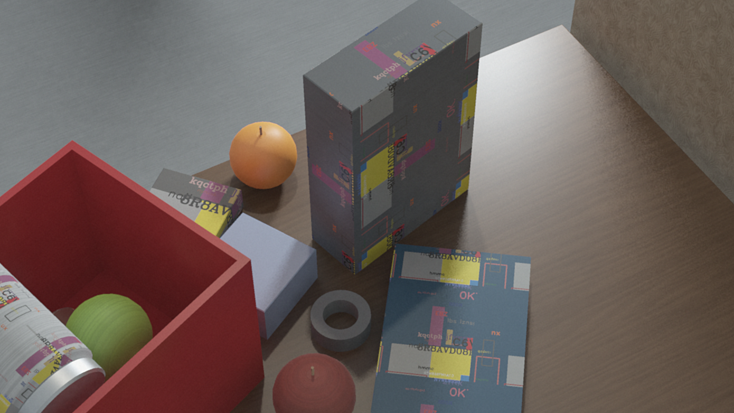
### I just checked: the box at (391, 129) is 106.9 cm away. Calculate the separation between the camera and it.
106.9 cm

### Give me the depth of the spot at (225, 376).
104.4 cm

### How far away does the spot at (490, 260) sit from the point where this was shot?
115.3 cm

